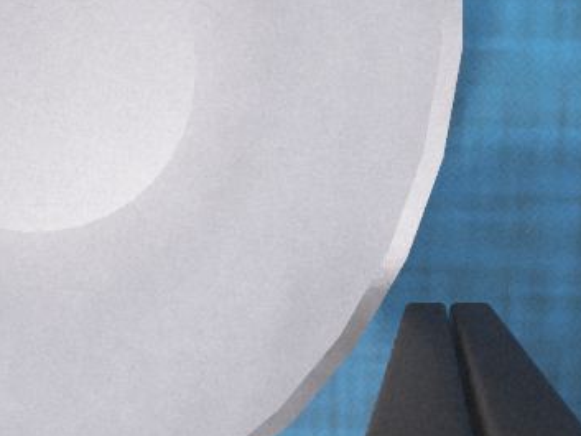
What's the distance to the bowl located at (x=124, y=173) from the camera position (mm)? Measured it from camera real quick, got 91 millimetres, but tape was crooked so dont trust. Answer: 135 millimetres
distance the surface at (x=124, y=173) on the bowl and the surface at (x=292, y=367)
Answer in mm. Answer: 68 millimetres
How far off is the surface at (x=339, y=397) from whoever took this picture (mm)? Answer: 137 millimetres
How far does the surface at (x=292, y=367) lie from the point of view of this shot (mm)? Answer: 90 millimetres
